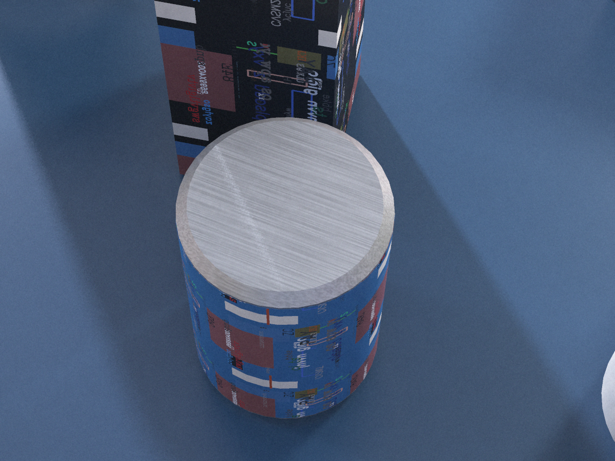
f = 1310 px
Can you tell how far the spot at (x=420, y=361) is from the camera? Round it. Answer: 21 inches
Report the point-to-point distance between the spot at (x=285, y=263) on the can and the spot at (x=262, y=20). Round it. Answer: 4 inches
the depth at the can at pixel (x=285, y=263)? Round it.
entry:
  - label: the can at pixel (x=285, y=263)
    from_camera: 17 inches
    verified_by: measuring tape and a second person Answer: 17 inches
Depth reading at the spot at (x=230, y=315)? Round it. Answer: 18 inches
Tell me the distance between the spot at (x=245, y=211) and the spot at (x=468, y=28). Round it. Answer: 9 inches
